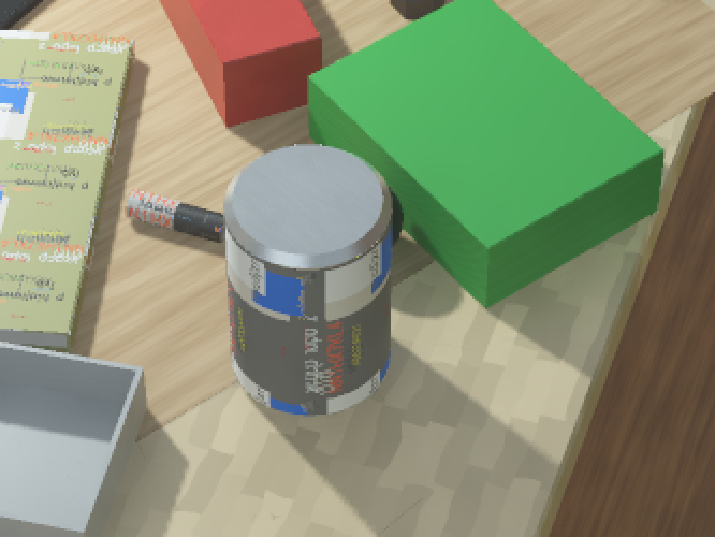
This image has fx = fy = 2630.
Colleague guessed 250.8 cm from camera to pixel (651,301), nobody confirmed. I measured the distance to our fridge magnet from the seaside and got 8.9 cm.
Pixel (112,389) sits 120.5 cm from the camera.
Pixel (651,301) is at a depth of 209 cm.
